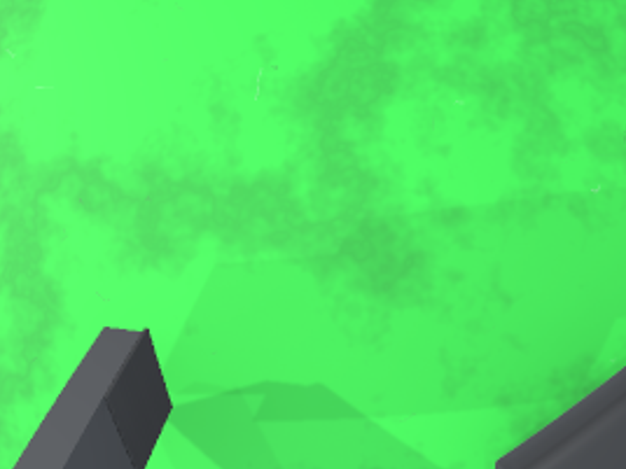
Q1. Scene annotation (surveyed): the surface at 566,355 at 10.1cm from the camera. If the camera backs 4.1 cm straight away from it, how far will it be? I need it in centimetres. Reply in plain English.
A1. It works out to 14.2 cm.

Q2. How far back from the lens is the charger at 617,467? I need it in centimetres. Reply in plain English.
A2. That's 8.2 cm.

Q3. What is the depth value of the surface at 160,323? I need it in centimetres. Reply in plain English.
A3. It's 10.8 cm away.

